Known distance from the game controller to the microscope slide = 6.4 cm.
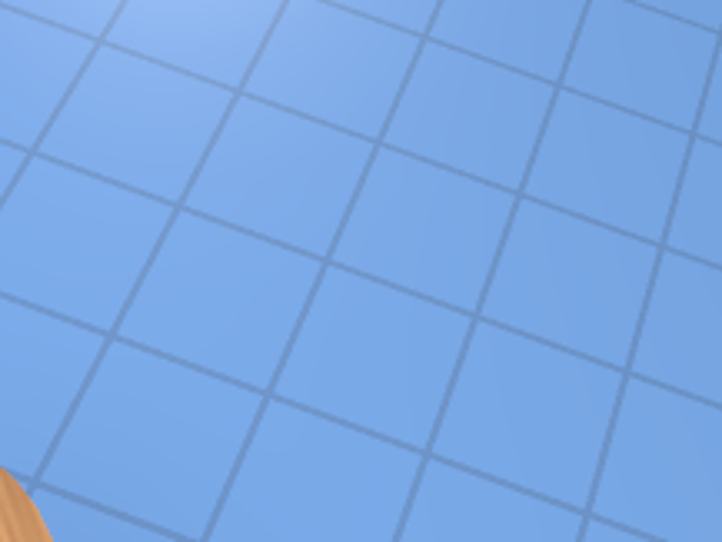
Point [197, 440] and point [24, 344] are 2.7 cm apart.
